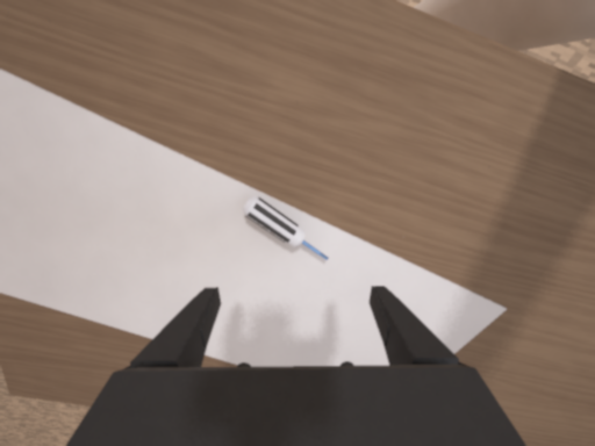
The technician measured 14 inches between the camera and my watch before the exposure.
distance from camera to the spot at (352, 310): 10.8 inches
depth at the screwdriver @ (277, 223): 8.1 inches
